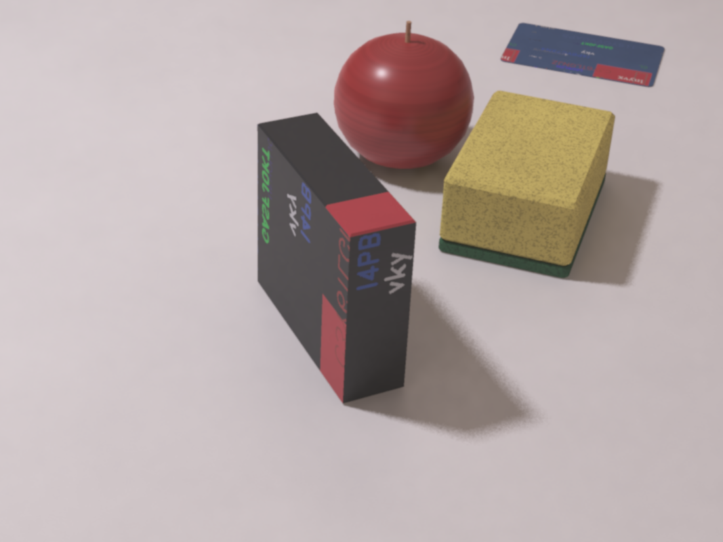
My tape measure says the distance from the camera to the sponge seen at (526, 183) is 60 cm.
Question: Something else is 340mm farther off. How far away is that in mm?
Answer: 940

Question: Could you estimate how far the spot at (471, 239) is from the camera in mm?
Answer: 613

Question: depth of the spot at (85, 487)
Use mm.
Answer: 492

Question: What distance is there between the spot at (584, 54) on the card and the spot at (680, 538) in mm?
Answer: 376

